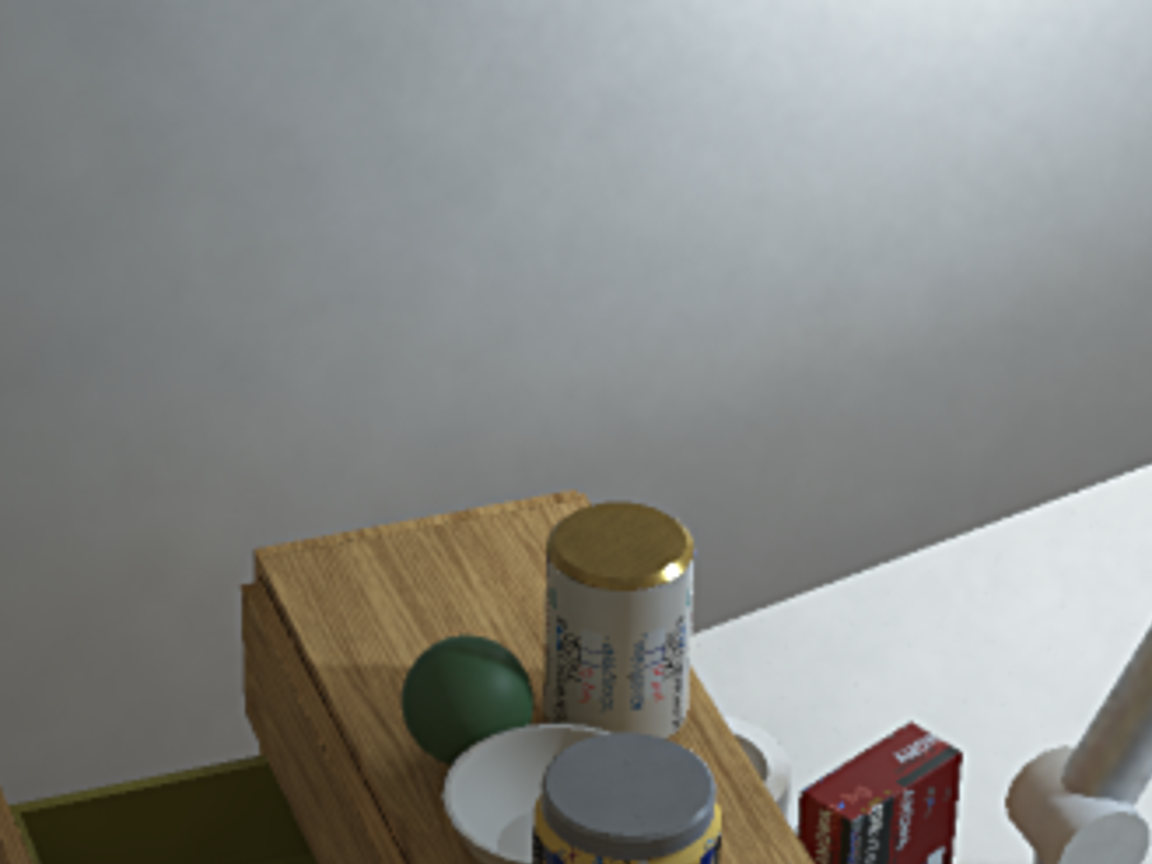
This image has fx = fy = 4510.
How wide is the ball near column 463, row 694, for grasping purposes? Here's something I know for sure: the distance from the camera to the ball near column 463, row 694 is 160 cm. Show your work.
Distance = 160.0 cm (given)
Edges: (408, 722), (520, 664)
Apparent size = sqrt((520 - 408)^2 + (722 - 664)^2) = 126 px
Real size = distance * apparent size / focal length = 160.0 * 126 / 4510 = 4.5 cm
